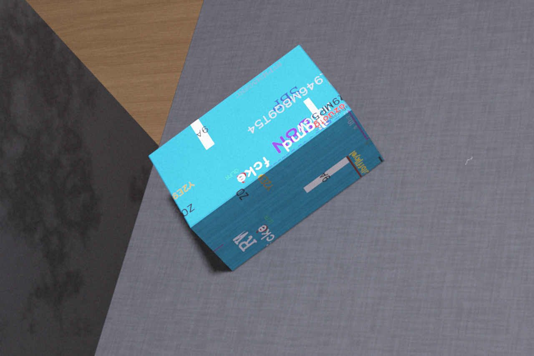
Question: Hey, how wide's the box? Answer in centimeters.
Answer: ~13.3 centimetres

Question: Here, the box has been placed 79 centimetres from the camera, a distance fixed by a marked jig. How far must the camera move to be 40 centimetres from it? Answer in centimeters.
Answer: 39 centimetres

